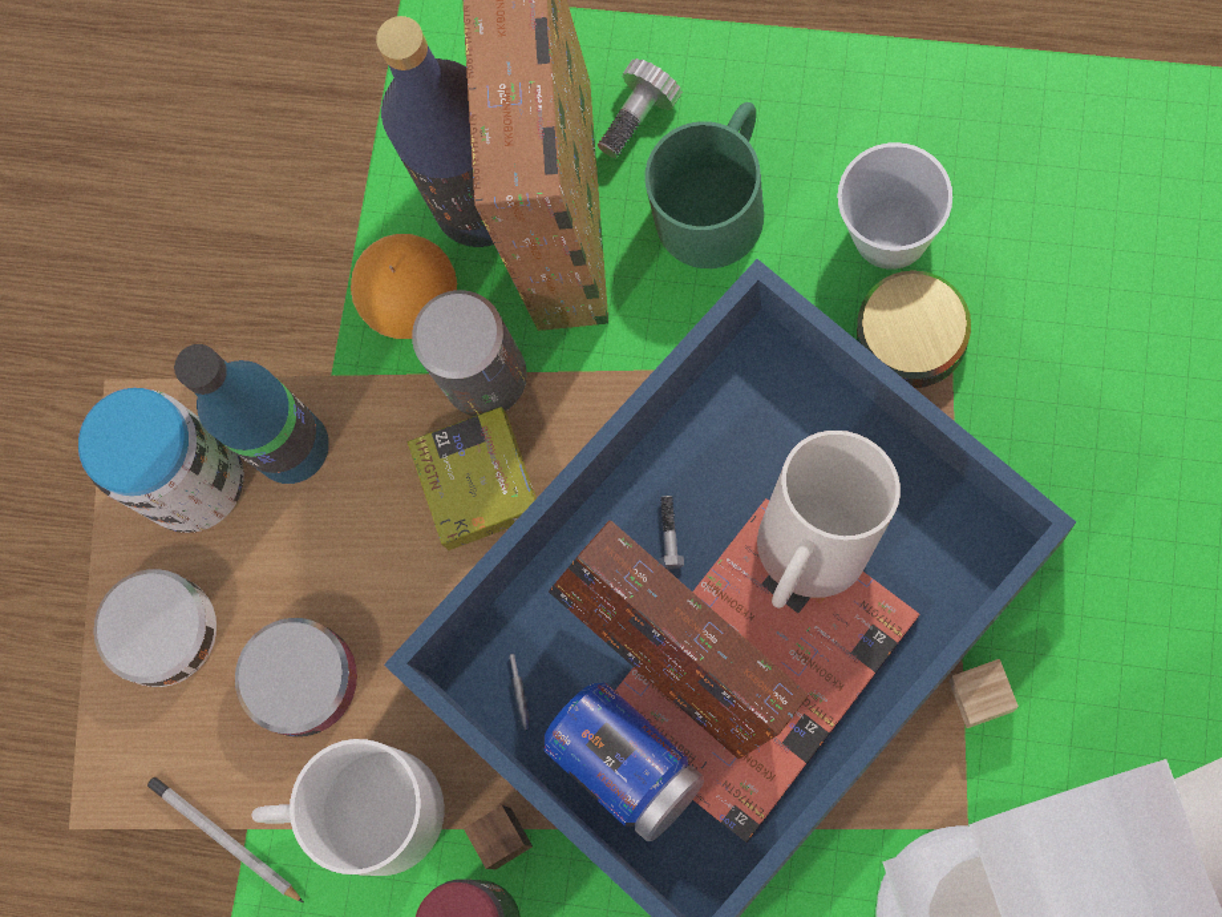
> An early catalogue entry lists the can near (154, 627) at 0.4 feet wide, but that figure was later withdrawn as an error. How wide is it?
0.3 feet.
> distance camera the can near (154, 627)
4.7 feet.
